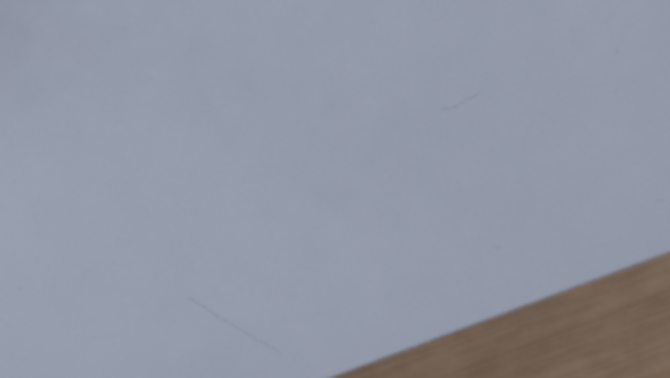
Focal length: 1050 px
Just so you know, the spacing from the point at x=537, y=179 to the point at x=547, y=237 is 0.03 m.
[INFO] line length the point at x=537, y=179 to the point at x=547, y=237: 0.03 m
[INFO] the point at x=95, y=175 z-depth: 0.47 m
